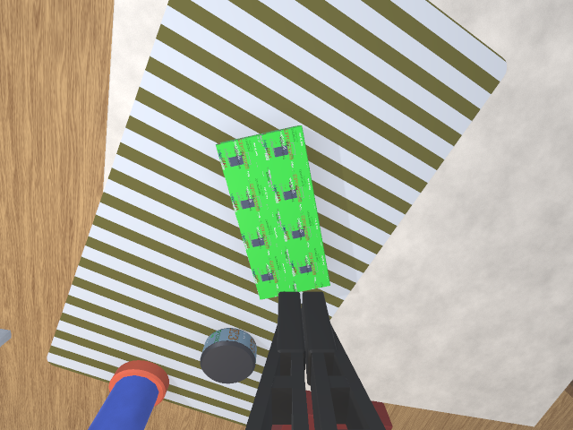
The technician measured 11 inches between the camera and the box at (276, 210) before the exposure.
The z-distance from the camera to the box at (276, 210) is 11 inches.
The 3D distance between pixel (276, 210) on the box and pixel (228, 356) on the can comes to 8 inches.
